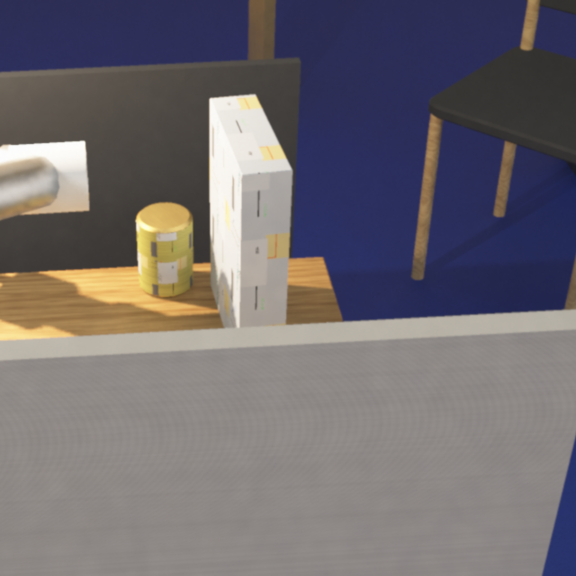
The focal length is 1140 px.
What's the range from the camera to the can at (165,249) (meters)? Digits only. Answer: 1.5
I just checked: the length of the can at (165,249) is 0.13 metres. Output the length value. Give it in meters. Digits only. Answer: 0.13
